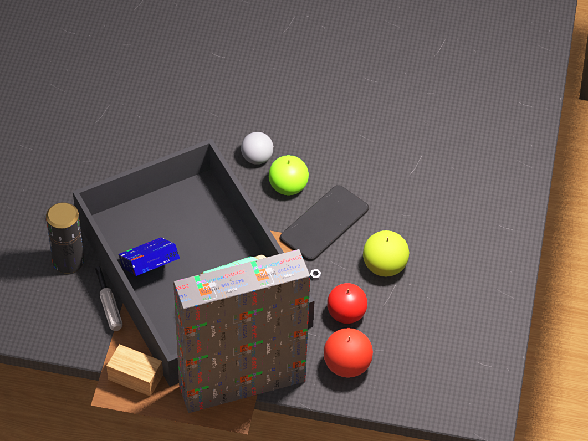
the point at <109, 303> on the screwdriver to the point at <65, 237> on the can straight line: 0.13 metres
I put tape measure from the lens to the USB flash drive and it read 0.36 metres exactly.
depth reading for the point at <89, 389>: 3.67 metres
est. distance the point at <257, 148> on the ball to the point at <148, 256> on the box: 0.31 metres
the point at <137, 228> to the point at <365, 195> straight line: 0.4 metres
